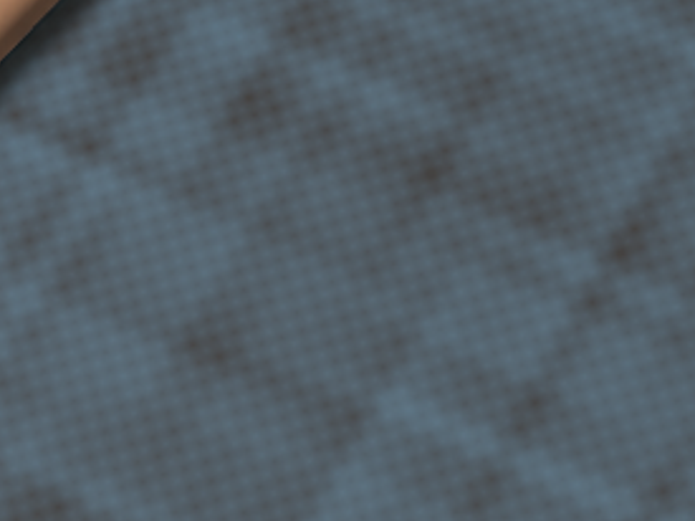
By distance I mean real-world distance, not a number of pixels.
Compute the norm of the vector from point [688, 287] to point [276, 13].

approximately 0.049 meters

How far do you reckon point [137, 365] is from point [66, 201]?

approximately 0.019 meters

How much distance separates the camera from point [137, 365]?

approximately 0.342 meters

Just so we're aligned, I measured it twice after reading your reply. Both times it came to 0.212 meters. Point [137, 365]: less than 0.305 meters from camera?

yes

